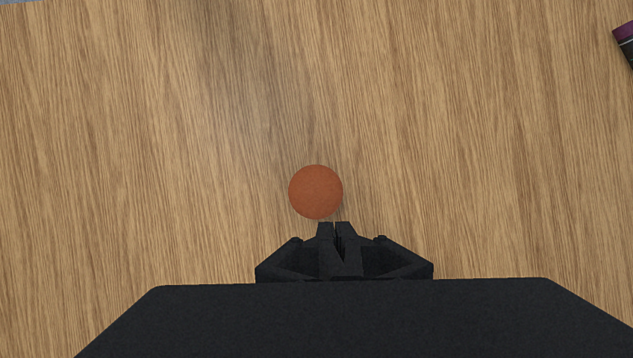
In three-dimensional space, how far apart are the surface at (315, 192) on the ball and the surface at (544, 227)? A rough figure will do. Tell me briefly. Roughly 0.28m in a straight line.
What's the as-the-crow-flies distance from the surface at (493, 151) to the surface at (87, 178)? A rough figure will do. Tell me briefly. Just about 0.46m.
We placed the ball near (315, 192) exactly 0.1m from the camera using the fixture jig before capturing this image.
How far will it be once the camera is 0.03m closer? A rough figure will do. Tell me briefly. That comes to 0.07m.
